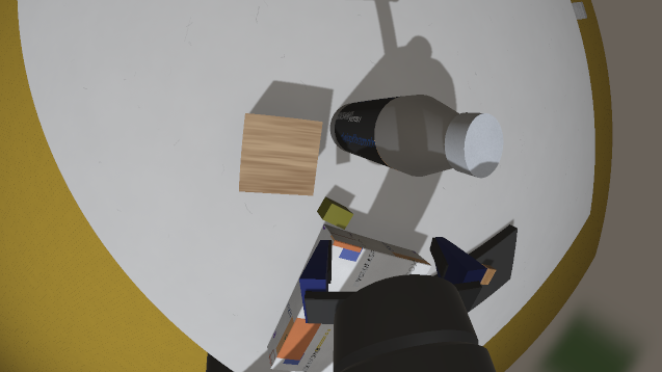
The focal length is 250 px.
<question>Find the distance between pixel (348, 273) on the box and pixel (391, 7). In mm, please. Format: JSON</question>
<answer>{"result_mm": 291}</answer>
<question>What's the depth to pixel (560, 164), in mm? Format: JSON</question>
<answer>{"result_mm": 410}</answer>
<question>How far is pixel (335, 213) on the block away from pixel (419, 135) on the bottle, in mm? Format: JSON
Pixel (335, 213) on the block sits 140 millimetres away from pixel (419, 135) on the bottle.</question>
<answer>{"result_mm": 140}</answer>
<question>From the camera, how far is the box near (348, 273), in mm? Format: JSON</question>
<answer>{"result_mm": 248}</answer>
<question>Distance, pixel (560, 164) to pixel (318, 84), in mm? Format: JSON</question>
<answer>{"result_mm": 578}</answer>
